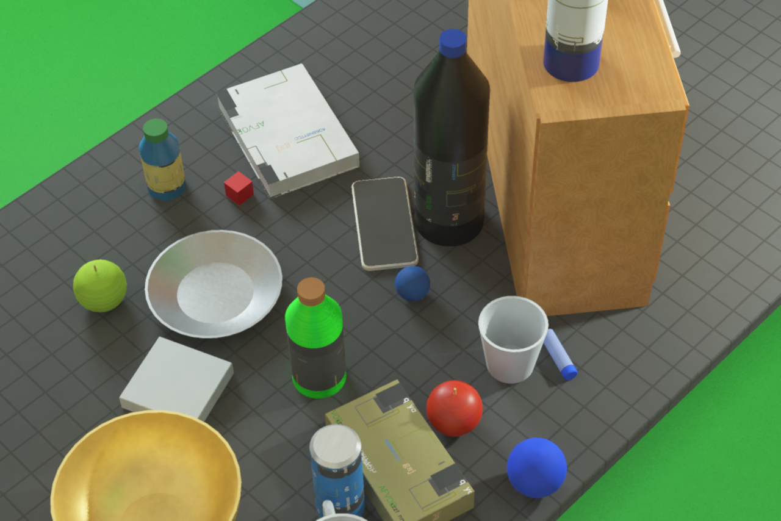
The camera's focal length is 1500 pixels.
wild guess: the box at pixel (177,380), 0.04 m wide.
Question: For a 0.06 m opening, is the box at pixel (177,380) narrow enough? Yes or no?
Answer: No.

